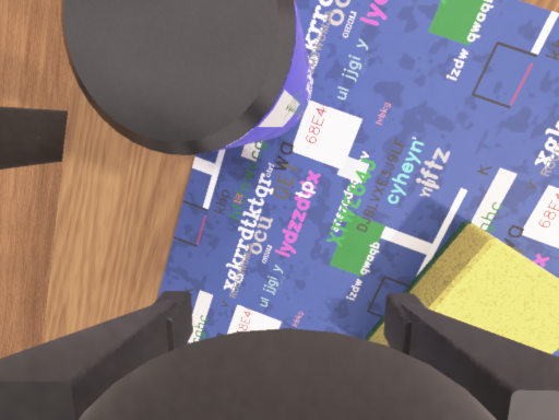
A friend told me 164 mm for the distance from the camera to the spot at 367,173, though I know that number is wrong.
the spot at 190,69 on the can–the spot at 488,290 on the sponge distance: 180 mm.
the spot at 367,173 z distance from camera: 206 mm.
